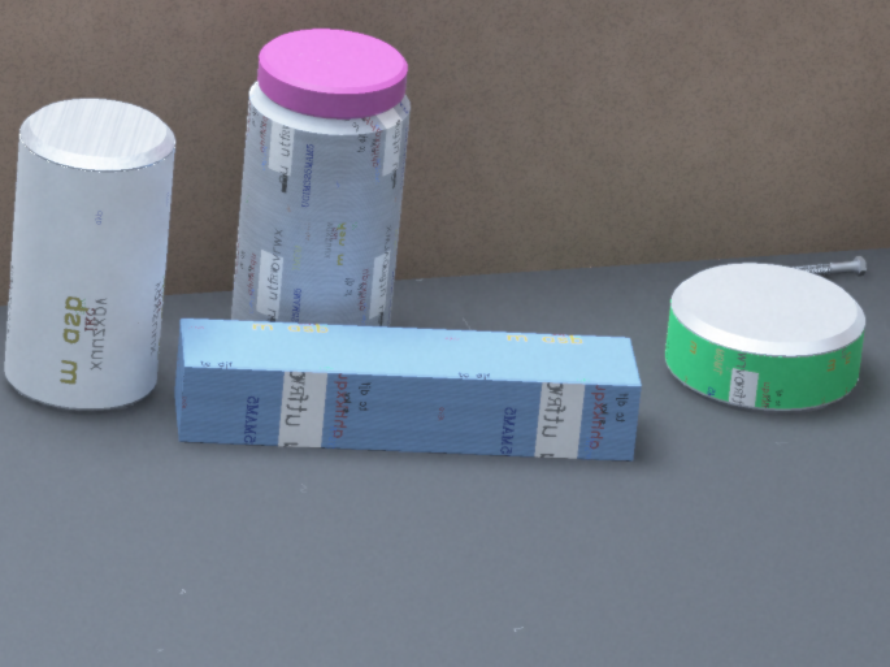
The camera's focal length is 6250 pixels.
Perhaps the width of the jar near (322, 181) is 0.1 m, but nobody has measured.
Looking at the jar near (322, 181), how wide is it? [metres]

0.07 m

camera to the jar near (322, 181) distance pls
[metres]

2.66 m

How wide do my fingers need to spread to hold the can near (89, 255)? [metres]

0.07 m

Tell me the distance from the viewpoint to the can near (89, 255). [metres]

2.64 m

